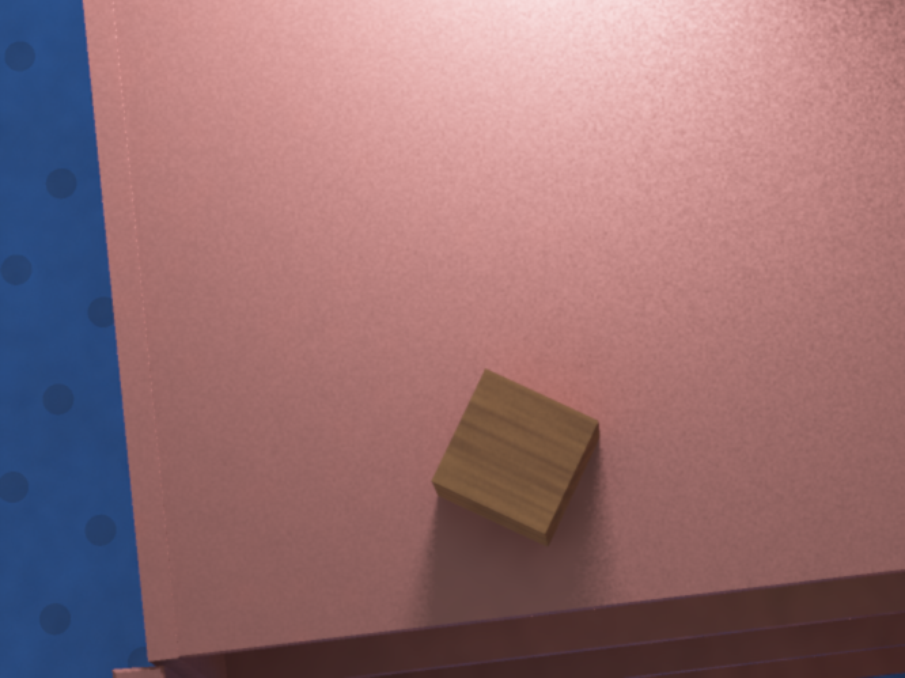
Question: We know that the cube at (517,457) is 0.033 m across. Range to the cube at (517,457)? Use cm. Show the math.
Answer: Physical size = 3.3 cm, as given
Edges: (457, 429), (576, 485)
Apparent size = √((576 - 457)² + (485 - 429)²) = 132 px
Focal length ≈ 4230 px
Depth = focal length × physical size / apparent size = 4230 × 3.3 / 132 = 105.8 cm
